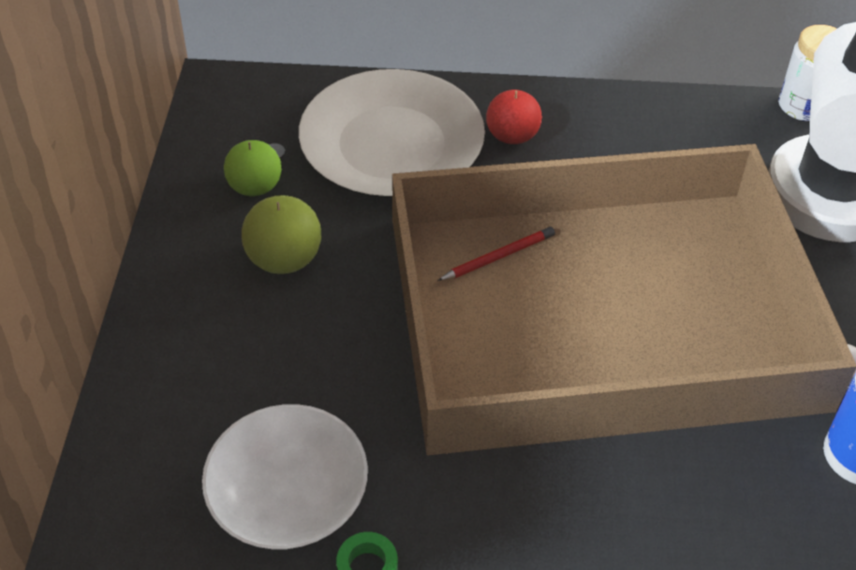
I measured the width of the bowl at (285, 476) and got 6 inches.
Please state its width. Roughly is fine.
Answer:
6 inches
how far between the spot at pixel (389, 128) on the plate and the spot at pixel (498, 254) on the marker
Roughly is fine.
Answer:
about 10 inches
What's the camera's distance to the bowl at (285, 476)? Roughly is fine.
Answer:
about 45 inches
